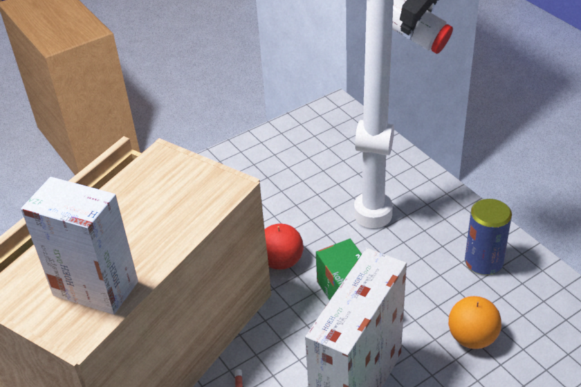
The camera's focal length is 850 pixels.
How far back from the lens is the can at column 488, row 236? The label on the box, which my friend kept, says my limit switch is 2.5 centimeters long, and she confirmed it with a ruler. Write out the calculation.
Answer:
Physical span ~ 13.2 cm
Endpoints: (481, 274), (493, 198)
Span in the image = sqrt((493 - 481)**2 + (274 - 198)**2) = 77 px
Distance from the camera = focal length * physical span / span in the image = 850 * 13.2 / 77 = 145.7 cm
